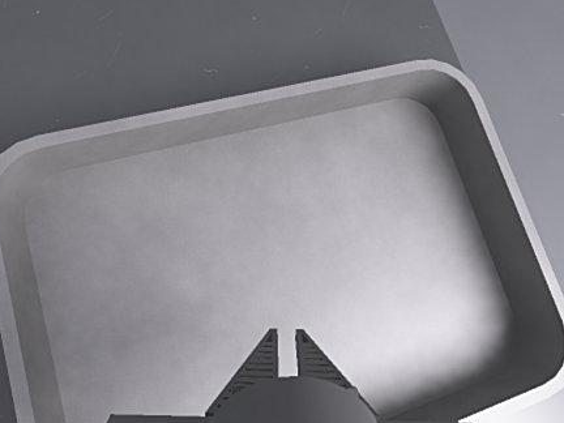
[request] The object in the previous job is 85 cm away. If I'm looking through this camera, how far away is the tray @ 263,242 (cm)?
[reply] It's roughly 26 cm from the lens.
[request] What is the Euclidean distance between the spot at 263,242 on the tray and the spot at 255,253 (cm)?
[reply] Roughly 1 cm in a straight line.
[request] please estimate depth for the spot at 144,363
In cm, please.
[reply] The depth is 23 cm.
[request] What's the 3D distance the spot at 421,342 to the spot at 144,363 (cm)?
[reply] ~17 cm
